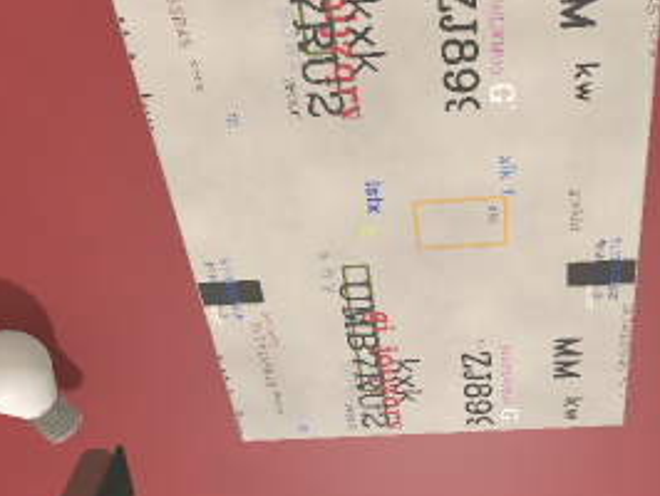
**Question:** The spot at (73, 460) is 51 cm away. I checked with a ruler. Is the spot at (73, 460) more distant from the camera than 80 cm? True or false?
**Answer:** false

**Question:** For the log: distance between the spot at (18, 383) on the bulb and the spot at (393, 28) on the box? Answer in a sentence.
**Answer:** A string stretched from the spot at (18, 383) on the bulb to the spot at (393, 28) on the box would measure 27 cm.

